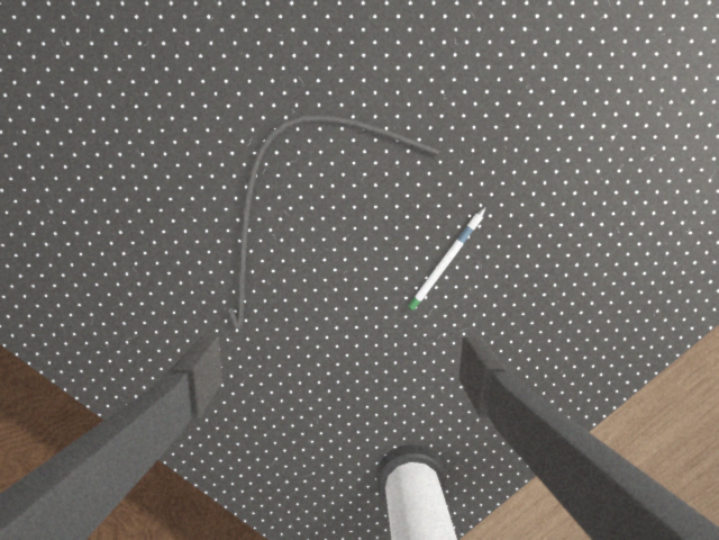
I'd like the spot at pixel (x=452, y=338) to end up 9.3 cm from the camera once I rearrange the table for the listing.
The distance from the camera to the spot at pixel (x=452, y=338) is 46.2 cm.
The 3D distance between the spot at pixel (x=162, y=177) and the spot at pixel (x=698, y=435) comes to 210.9 cm.
